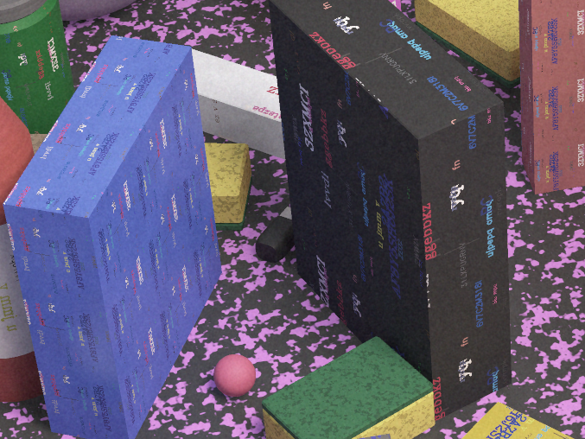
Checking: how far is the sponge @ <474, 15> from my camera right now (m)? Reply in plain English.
I'd estimate 1.79 metres.
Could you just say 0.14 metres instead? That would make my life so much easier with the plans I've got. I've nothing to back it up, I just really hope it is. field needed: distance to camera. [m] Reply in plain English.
Estimated at 1.79 metres.
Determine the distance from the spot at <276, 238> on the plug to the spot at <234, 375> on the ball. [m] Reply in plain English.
That's roughly 0.14 metres.
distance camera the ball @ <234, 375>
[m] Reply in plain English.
Roughly 1.54 metres.
